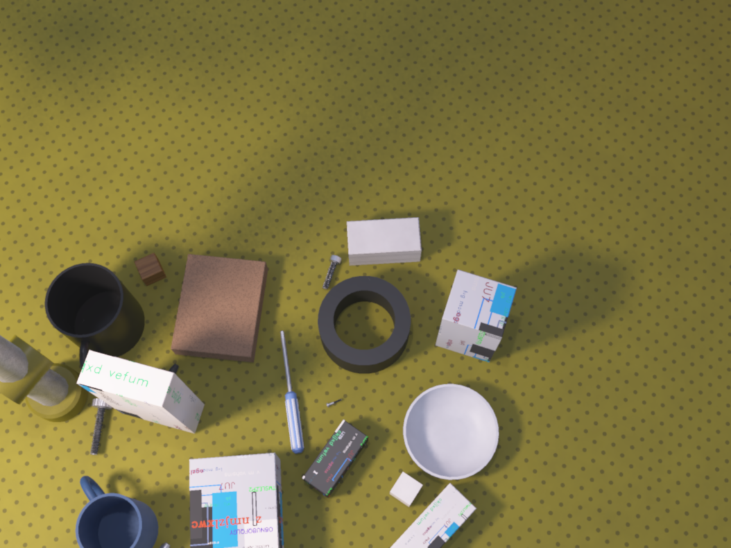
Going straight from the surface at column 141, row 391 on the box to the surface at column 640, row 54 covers 830 mm.
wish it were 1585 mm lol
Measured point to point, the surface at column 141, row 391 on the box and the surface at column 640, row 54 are 830 mm apart.
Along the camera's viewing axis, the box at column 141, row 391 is 952 mm out.
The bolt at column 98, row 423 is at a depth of 1109 mm.
